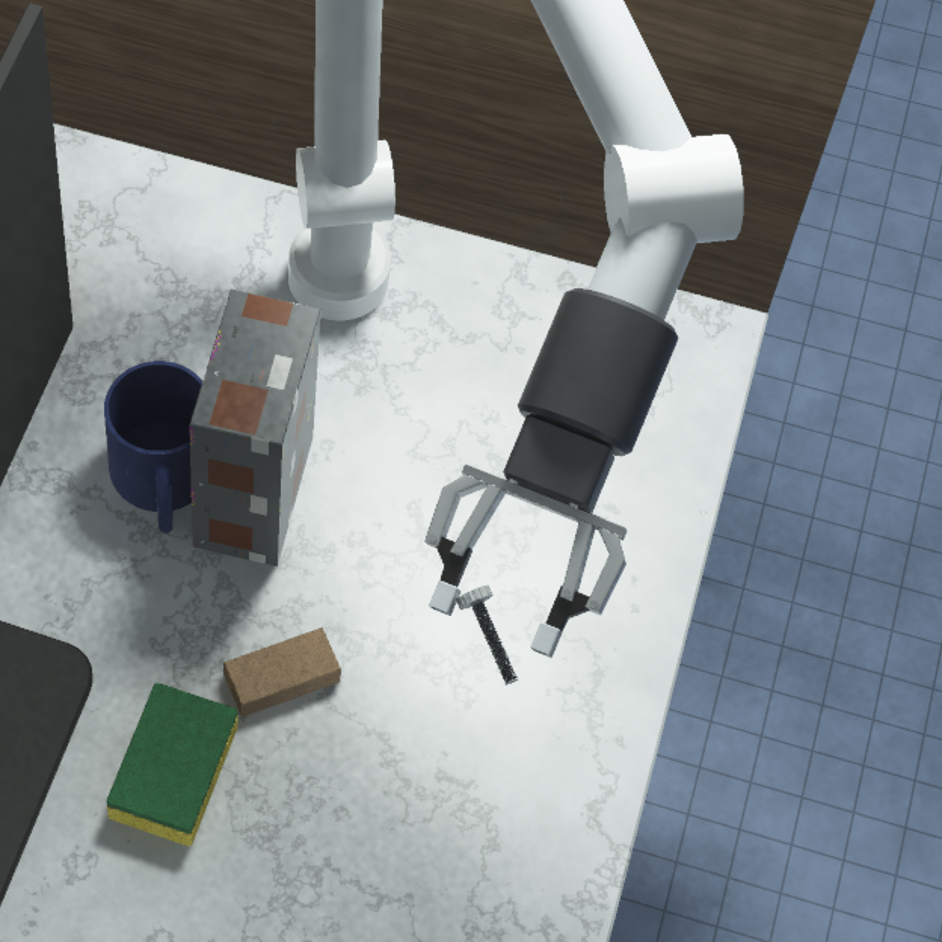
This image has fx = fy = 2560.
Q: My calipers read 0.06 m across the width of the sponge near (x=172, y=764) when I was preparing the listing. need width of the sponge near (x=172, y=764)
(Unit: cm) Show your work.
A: True span = 6.0 cm (your figure)
So the width is 6.0 cm.
